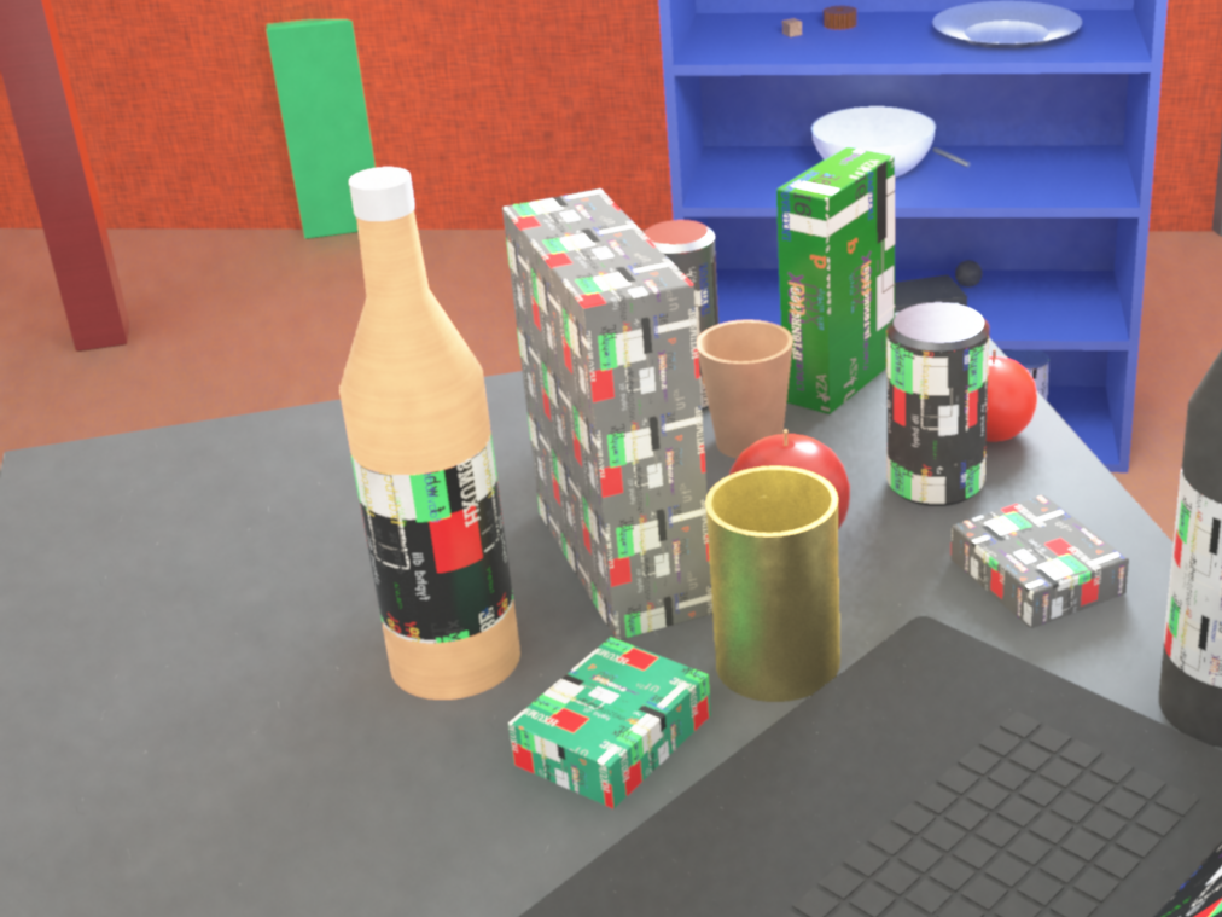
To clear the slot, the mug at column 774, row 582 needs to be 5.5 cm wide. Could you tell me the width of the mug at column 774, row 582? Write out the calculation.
Distance ≈ 94.0 cm
Edges: (712, 585), (839, 582)
Apparent size = √((839 - 712)² + (585 - 582)²) = 127 px
Focal length ≈ 1700 px
Real size = distance · apparent size / focal length = 94.0 · 127 / 1700 = 7.0 cm
